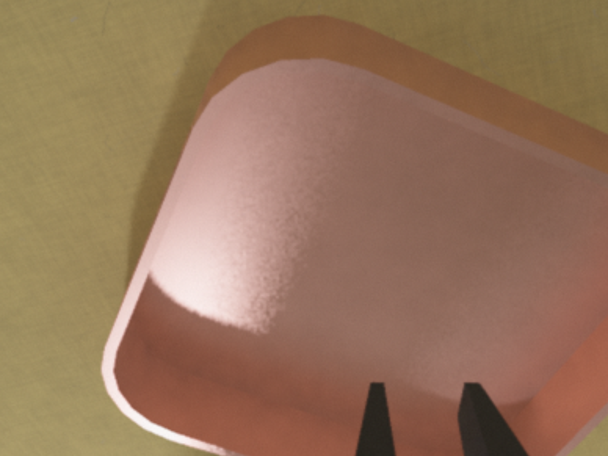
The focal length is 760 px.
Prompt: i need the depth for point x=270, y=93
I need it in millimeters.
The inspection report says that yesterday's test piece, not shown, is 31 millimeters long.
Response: 251

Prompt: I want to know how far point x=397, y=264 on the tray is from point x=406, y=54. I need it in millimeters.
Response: 88

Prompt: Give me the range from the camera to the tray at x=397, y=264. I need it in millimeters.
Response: 291

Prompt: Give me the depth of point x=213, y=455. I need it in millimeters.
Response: 365

